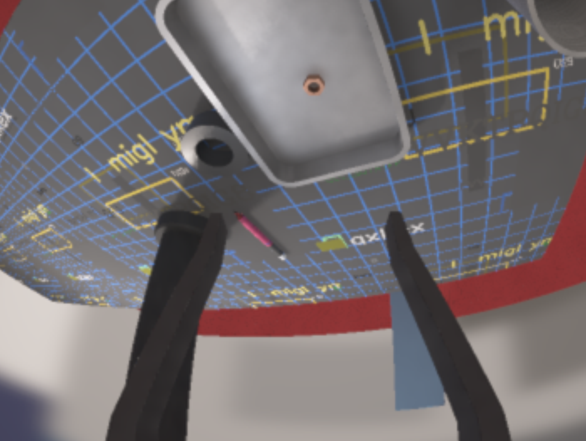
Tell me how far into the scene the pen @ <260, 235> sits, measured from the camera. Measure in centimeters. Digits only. 35.7
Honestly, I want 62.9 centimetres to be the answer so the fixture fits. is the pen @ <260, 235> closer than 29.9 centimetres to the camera nope
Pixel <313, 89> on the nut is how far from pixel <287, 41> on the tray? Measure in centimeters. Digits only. 3.9
